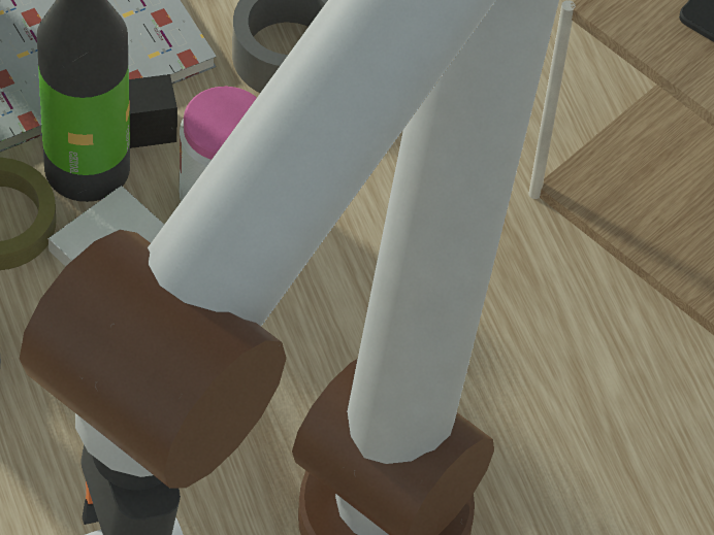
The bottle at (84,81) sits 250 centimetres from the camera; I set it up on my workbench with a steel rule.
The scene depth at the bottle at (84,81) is 250 centimetres.
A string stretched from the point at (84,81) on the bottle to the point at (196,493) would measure 36 centimetres.
